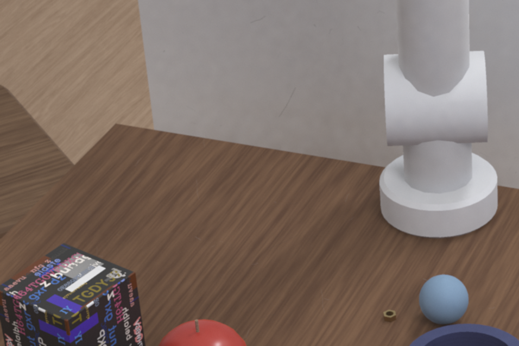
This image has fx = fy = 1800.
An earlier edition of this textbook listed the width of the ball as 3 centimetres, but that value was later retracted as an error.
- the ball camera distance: 143 centimetres.
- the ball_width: 4 centimetres.
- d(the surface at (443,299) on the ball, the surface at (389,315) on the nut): 6 centimetres.
